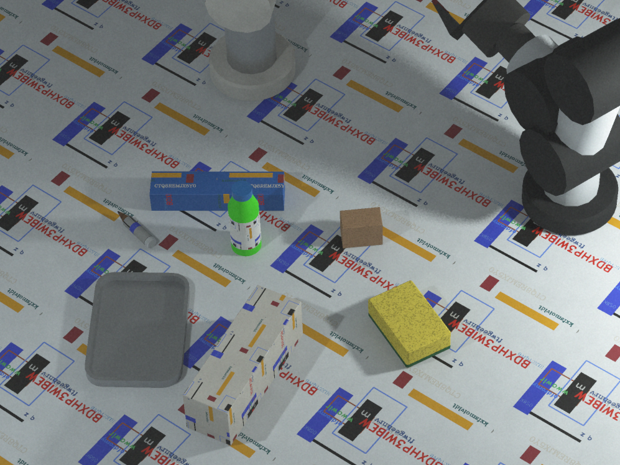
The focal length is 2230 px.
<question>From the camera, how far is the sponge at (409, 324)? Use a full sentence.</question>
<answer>Seen from the camera, the sponge at (409, 324) lies at a depth of 3.19 m.</answer>
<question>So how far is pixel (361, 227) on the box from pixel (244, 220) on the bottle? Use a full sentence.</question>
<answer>The vector from pixel (361, 227) on the box to pixel (244, 220) on the bottle has a length of 0.18 m.</answer>
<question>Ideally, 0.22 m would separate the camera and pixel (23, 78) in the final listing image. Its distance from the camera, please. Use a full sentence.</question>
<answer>The range from the camera to pixel (23, 78) is 3.58 m.</answer>
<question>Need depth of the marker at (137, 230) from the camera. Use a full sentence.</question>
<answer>The range from the camera to the marker at (137, 230) is 3.35 m.</answer>
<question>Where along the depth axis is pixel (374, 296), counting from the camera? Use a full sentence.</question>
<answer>Along the camera's viewing axis, pixel (374, 296) is 3.23 m out.</answer>
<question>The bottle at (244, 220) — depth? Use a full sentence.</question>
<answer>The depth at the bottle at (244, 220) is 3.27 m.</answer>
